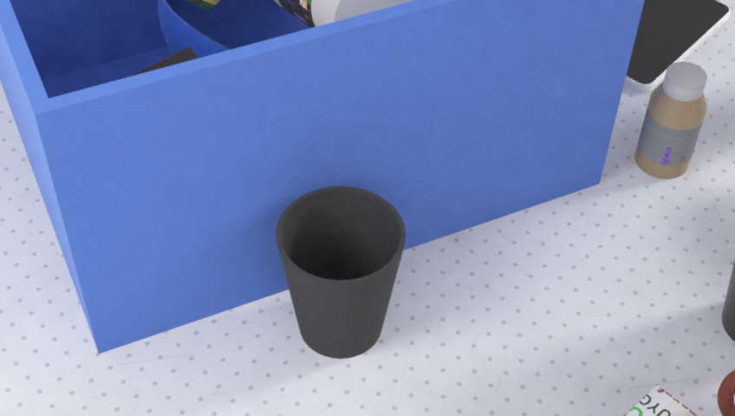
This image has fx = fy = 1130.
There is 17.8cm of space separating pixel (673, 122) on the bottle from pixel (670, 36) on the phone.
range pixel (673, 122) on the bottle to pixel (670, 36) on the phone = 17.8cm
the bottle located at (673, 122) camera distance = 84.8cm
